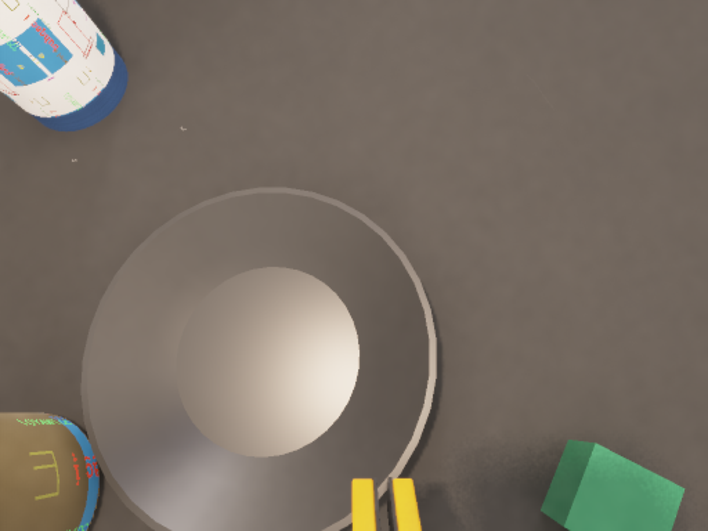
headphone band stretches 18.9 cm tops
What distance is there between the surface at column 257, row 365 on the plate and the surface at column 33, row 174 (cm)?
18.8 cm.
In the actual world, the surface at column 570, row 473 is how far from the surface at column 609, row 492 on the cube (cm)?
1.7 cm.
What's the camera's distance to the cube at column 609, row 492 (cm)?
17.5 cm.
